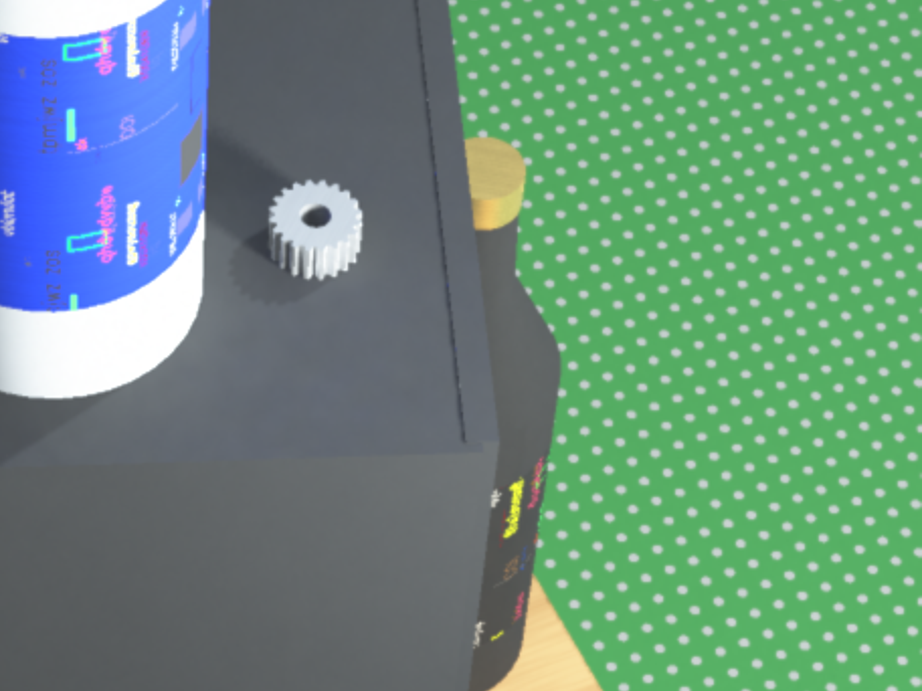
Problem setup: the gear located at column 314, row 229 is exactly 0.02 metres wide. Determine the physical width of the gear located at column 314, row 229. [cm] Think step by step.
Actual size = 2.0 cm, as given
No estimate is needed, so the answer is 2.0 cm.
